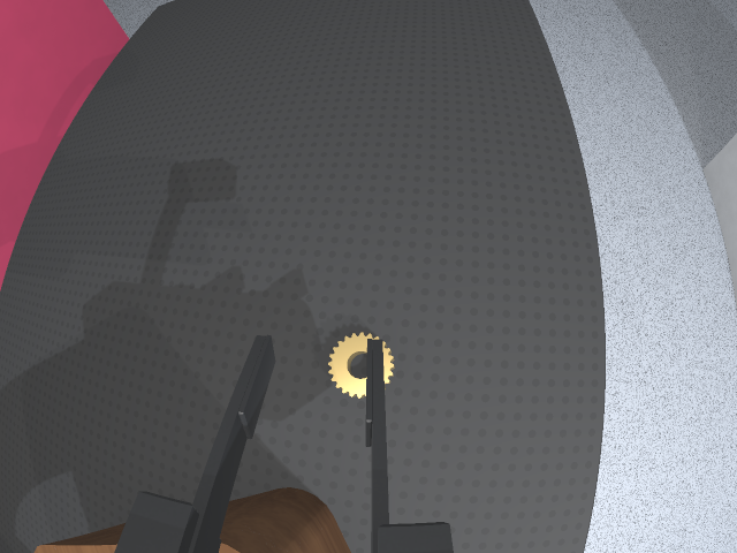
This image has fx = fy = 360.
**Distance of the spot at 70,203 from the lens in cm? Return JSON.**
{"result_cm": 26.4}

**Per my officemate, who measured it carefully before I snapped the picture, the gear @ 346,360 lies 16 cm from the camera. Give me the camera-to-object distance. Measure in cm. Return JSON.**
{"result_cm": 16}

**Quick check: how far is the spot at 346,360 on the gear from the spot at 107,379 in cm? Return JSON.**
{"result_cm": 16.2}

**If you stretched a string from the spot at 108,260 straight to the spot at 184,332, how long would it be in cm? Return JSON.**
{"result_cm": 9.6}

